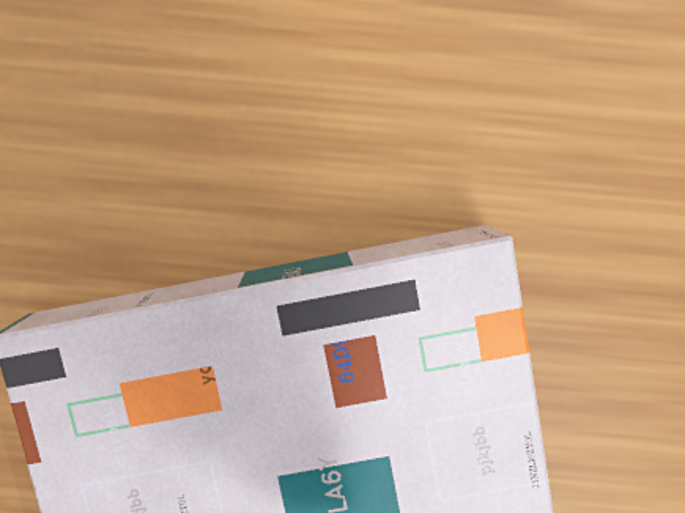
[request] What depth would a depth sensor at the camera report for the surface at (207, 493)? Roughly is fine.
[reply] 6in
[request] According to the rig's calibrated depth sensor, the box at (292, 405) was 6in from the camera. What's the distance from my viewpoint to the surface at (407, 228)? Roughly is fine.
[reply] 7in
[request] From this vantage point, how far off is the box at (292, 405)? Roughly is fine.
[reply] 6in
